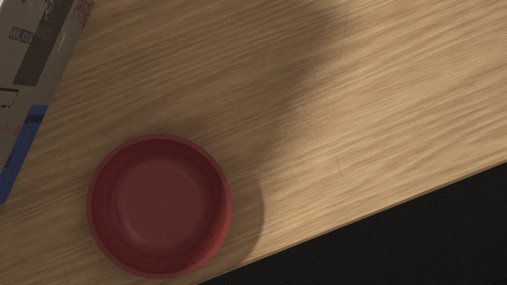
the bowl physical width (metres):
0.083
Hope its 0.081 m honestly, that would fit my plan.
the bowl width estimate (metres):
0.083
